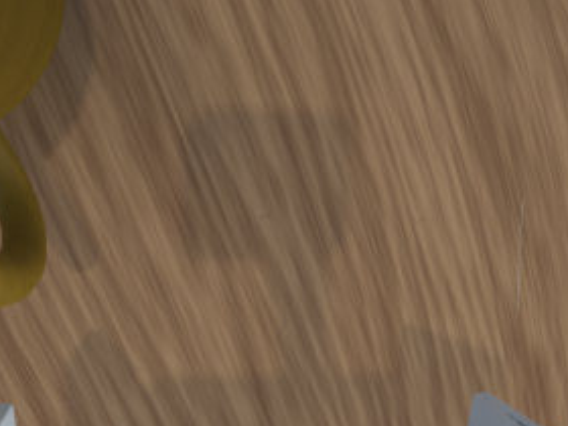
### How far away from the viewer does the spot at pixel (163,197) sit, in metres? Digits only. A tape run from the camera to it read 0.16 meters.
0.16

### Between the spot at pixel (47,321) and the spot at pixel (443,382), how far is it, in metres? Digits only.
0.115

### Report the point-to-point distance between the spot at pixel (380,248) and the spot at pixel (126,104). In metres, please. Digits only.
0.076

